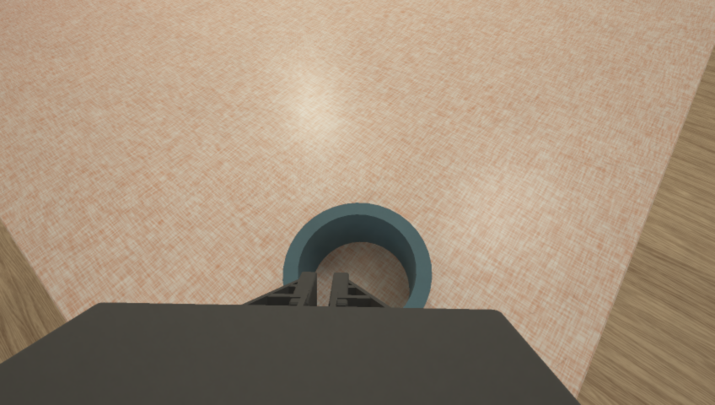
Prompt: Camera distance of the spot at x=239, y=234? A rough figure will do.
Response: ~10 in

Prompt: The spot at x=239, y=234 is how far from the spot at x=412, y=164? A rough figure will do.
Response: ~7 in

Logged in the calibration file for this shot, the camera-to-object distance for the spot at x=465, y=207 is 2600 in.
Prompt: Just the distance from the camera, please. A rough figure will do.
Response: 2600 in can't be right. It looks like about 11 in.

